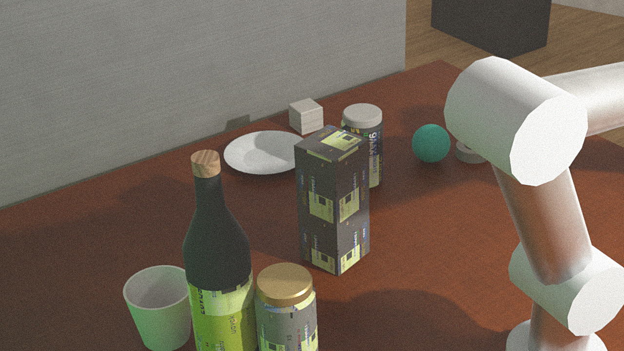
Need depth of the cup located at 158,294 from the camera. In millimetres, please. 1113 mm
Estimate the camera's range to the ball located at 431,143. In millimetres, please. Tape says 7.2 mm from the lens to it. About 1407 mm, going by the photo. Is 7.2 mm a typo?
